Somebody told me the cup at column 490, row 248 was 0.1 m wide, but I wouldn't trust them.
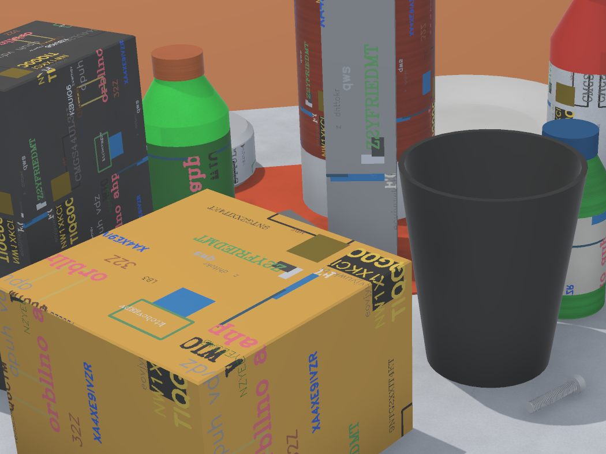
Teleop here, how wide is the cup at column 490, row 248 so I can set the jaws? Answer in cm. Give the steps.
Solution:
Distance from the camera ≈ 60.7 cm
Opposite edges: (409, 241), (567, 272)
Size in pixels = √((567 - 409)² + (272 - 241)²) = 161 px
Focal length ≈ 1250 px
Real size = distance from the camera × size in pixels / focal length = 60.7 × 161 / 1250 = 7.8 cm
